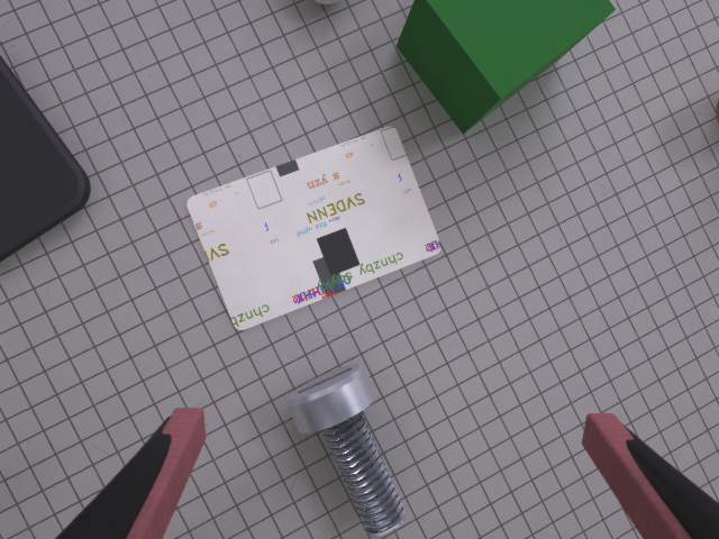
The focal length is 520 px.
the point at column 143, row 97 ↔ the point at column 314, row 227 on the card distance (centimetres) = 8
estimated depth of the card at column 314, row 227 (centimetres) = 20.1
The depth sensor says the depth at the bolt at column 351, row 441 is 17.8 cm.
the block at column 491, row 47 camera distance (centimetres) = 17
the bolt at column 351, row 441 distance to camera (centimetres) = 17.8
